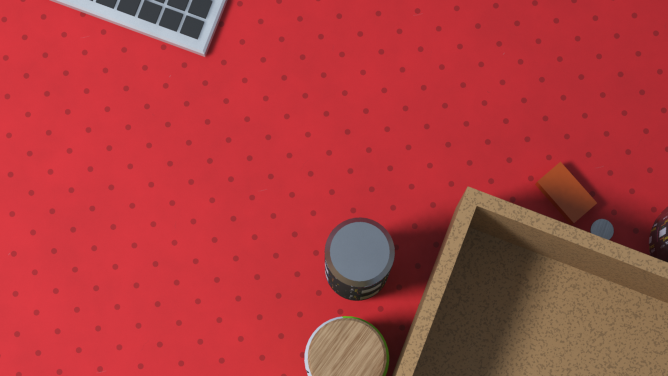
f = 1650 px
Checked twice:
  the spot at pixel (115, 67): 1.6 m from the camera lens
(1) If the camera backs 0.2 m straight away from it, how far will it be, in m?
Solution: That comes to 1.8 m.
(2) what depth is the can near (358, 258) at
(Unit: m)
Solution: Seen from the camera, the can near (358, 258) lies at a depth of 1.4 m.
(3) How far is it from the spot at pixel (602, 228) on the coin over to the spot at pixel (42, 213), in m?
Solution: The Euclidean distance from the spot at pixel (602, 228) on the coin to the spot at pixel (42, 213) measures 0.5 m.
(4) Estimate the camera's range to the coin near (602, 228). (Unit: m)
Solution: The scene depth at the coin near (602, 228) is 1.6 m.
